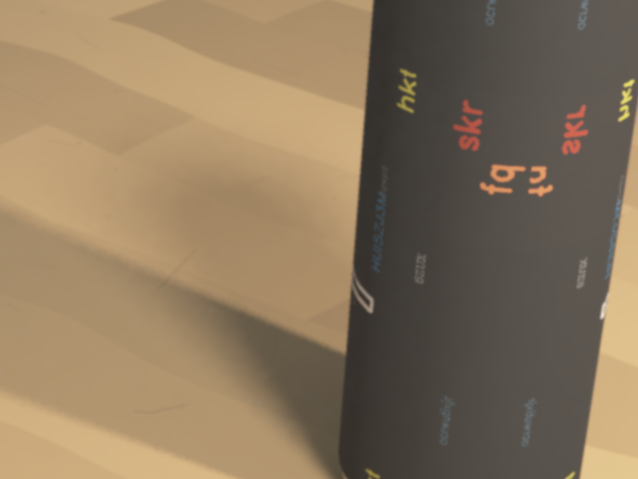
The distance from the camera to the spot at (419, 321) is 34.7 centimetres.
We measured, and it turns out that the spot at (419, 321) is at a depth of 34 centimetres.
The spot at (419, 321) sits 34 centimetres from the camera.
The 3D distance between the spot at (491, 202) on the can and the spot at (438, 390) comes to 4.2 centimetres.
